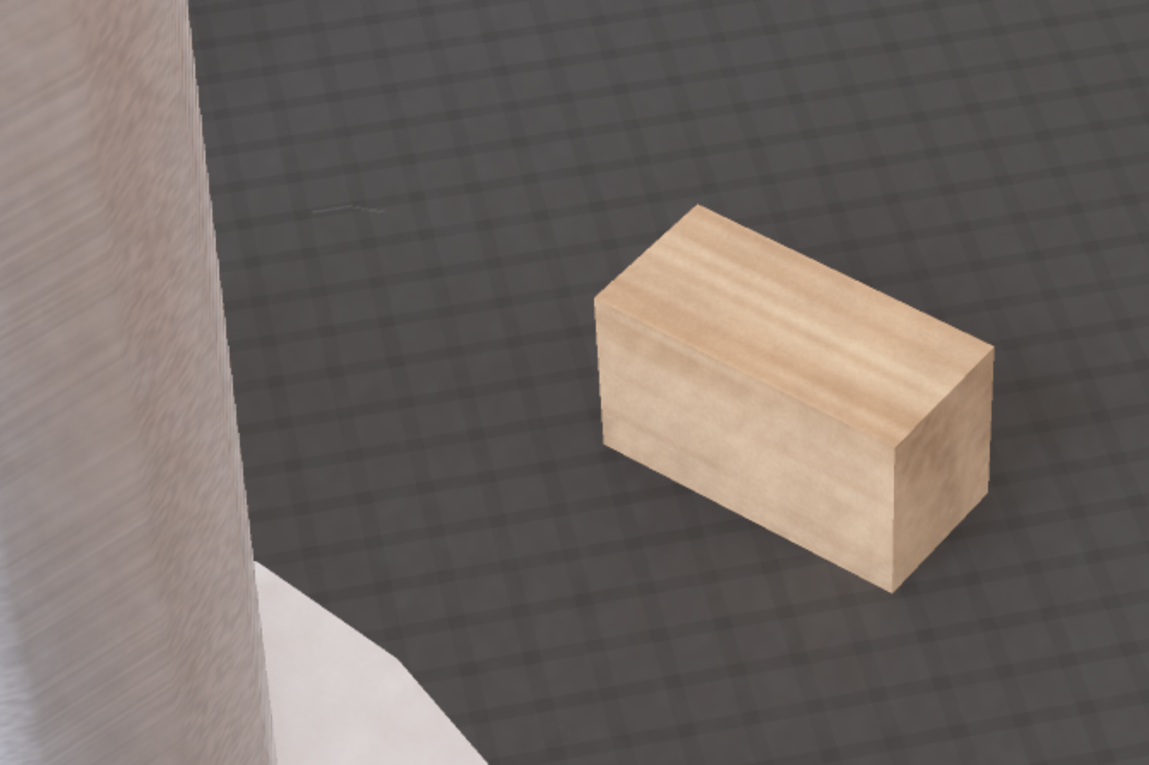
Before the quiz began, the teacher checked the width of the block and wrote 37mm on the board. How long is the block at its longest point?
61mm

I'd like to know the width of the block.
37mm

